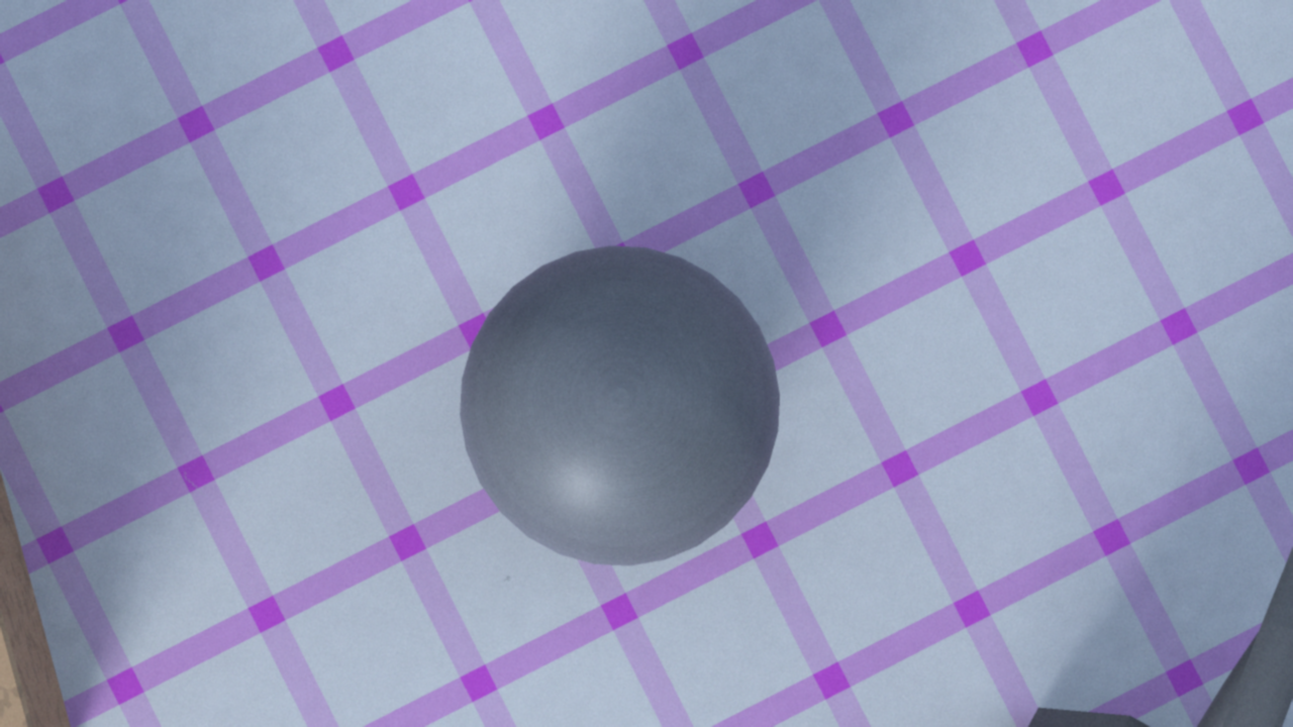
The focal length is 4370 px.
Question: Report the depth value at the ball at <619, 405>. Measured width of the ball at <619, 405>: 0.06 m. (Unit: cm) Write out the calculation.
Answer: Physical size = 6.0 cm (as stated)
Endpoints: (501, 300), (739, 511)
Apparent size = sqrt((739 - 501)^2 + (511 - 300)^2) = 318 px
Distance from the camera = focal length * physical size / apparent size = 4370 * 6.0 / 318 = 82.5 cm
